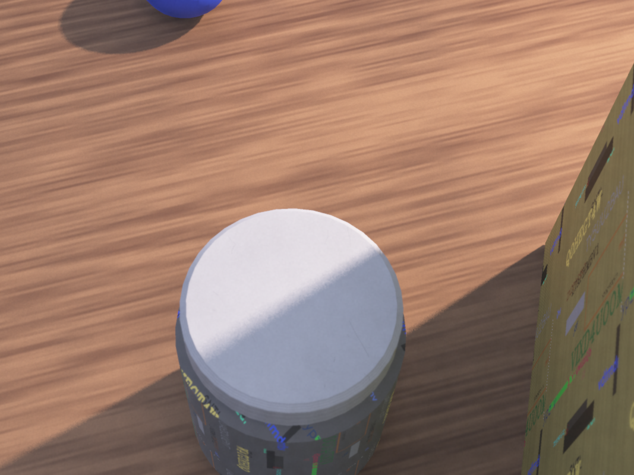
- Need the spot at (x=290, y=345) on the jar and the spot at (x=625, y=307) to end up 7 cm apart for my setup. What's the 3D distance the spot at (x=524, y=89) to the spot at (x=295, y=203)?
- 11.5 cm.
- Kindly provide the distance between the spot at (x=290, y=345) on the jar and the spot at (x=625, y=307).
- 9 cm.
